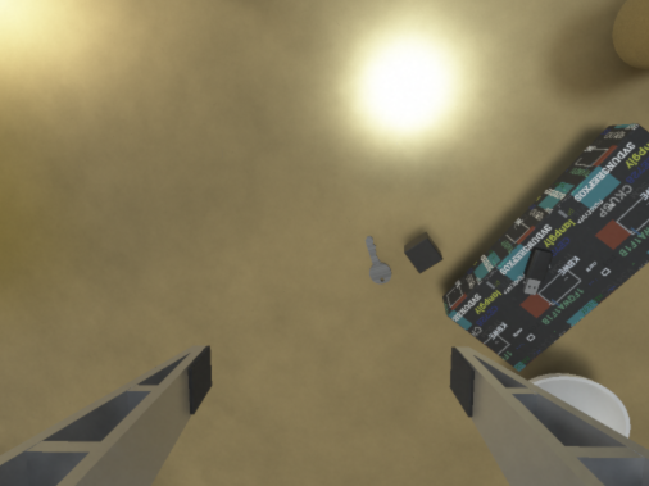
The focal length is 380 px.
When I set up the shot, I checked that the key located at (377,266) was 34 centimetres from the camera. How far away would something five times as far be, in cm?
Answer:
170 centimetres
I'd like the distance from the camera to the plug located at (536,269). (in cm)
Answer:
27 centimetres
